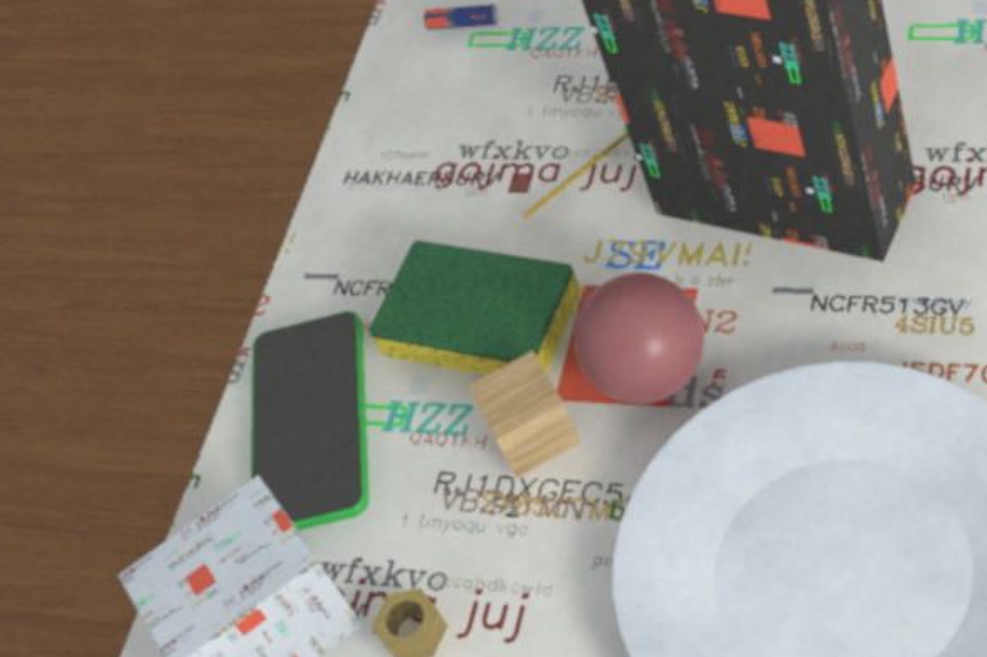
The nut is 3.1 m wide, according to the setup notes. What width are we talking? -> About 3.1 cm, going by the photo. Is 3.1 m a typo?
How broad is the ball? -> 6.9 cm.
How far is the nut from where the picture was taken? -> 97.8 cm.
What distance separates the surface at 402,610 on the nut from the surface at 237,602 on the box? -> 9.1 cm.
